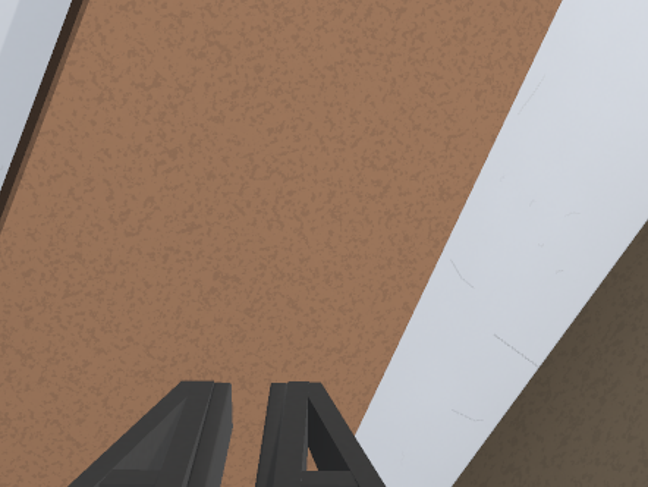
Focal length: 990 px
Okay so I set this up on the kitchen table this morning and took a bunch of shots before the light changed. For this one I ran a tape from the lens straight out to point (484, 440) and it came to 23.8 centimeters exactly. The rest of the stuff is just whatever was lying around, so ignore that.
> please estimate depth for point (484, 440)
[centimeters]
23.8 centimetres
